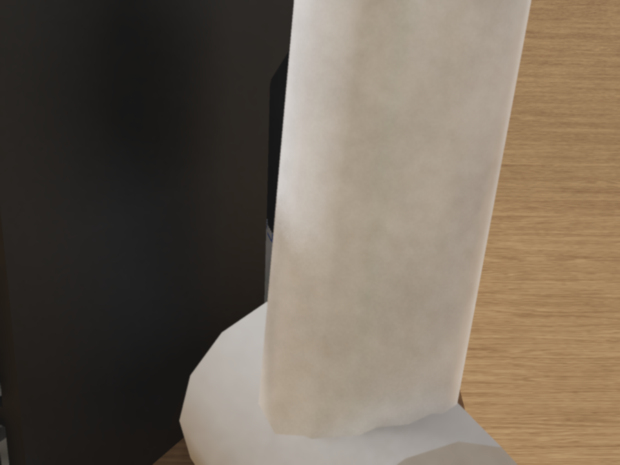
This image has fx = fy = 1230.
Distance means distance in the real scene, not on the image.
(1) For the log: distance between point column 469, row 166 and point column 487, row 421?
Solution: 158.9cm
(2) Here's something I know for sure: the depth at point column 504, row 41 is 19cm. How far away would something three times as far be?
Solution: 57cm
